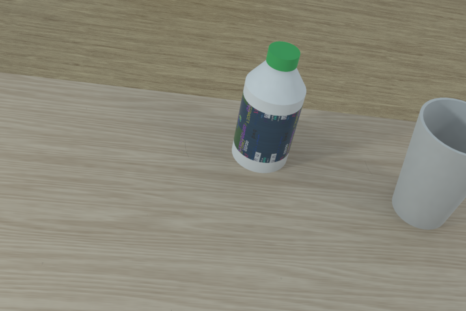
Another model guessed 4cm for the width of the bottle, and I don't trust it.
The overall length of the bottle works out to 14cm.
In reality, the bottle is 6cm wide.
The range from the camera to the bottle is 53cm.
